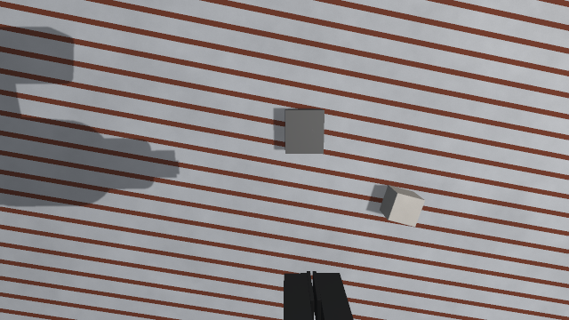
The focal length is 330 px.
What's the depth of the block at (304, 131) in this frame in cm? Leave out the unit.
31.5
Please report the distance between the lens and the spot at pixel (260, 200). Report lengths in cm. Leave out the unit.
35
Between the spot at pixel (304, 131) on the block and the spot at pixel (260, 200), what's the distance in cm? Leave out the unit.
9
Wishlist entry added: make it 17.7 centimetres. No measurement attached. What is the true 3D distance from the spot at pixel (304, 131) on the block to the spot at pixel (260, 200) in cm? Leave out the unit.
9
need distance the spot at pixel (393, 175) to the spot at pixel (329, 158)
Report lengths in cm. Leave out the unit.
7
